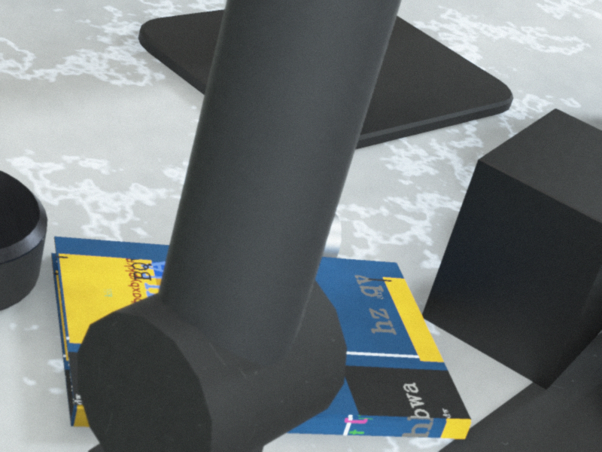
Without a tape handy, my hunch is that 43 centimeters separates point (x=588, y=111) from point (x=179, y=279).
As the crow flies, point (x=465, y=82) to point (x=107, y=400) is 52.8 centimeters.
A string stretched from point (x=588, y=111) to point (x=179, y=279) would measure 59.2 centimeters.
